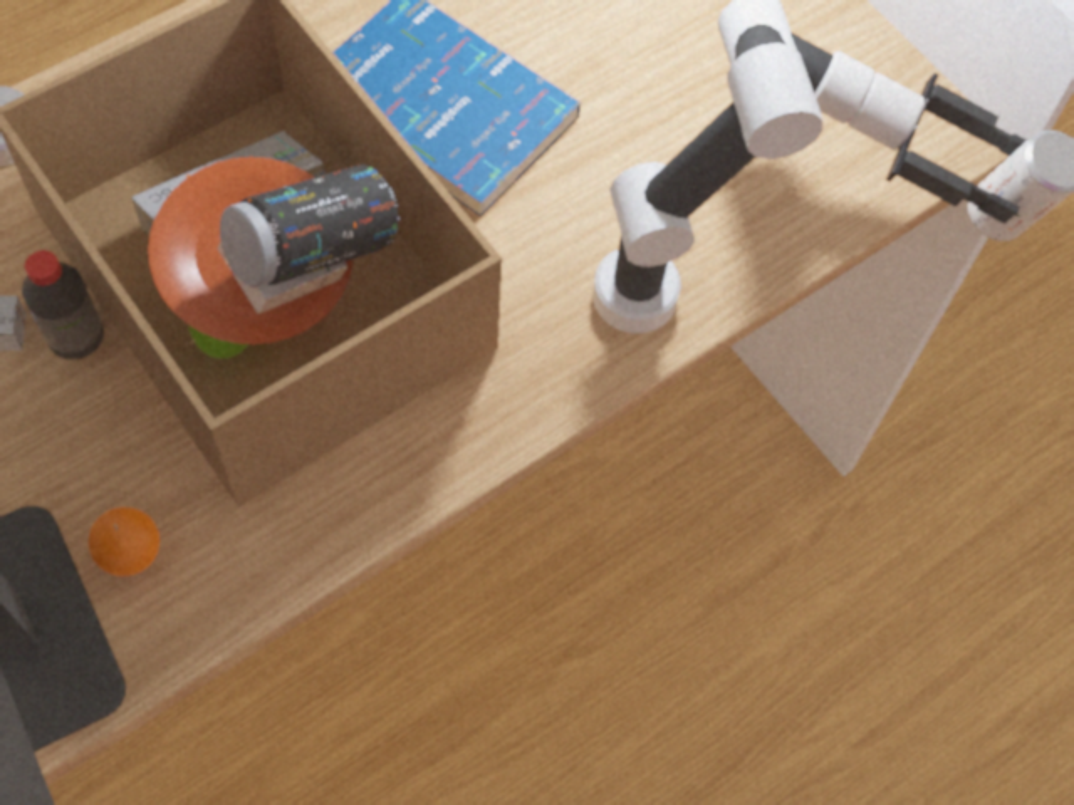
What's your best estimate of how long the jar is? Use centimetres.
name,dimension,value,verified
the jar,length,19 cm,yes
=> Along its longest axis, the jar measures 19 cm.
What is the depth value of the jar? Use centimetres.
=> The distance between the lens and the jar is 155 cm.
